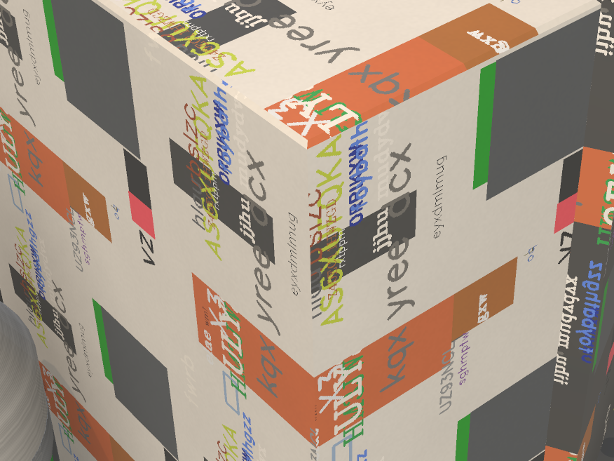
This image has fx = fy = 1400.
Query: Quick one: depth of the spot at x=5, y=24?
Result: 26.4 centimeters.
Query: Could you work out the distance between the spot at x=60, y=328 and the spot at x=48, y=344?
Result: 1.4 centimeters.
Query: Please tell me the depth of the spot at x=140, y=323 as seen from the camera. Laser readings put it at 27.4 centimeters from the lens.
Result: 27.4 centimeters.
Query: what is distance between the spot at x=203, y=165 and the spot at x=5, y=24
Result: 6.4 centimeters.
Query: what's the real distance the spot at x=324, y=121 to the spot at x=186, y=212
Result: 4.5 centimeters.
